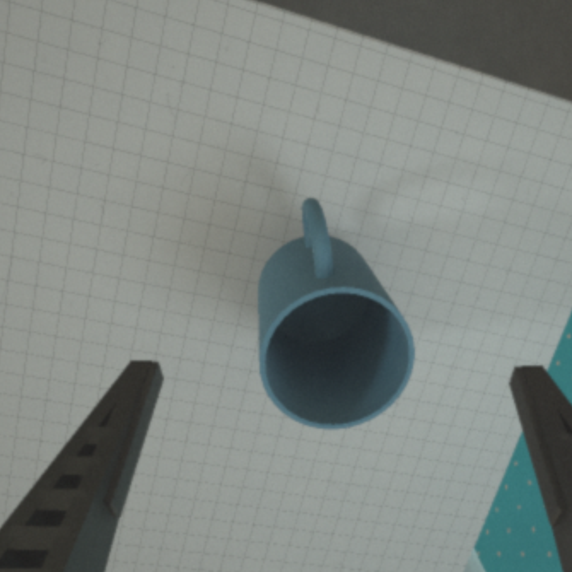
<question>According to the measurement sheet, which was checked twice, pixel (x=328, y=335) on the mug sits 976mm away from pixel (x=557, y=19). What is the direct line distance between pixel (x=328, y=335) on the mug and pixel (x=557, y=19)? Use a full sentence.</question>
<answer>Pixel (x=328, y=335) on the mug and pixel (x=557, y=19) are 976mm apart.</answer>
